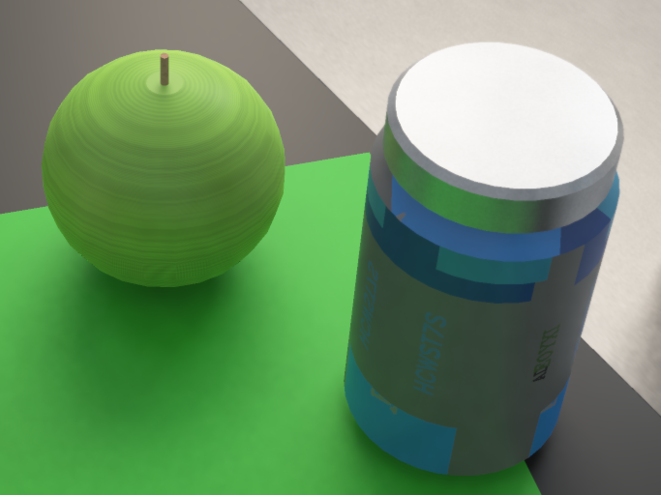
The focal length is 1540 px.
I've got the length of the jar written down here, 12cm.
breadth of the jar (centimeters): 6
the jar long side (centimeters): 12
